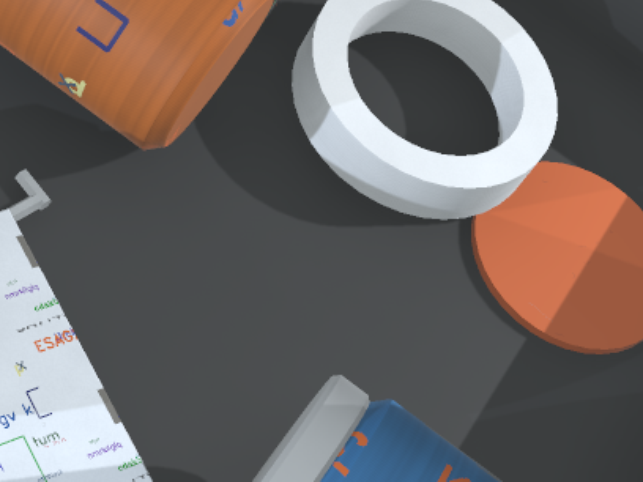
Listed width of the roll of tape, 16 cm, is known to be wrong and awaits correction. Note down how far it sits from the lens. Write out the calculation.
Actual size: about 10.3 cm
Opposite edges: (318, 15), (527, 172)
Size in pixels = sqrt((527 - 318)^2 + (172 - 15)^2) = 261 px
Focal length: about 2130 px
Depth = focal length * actual size / size in pixels = 2130 * 10.3 / 261 = 84.1 cm
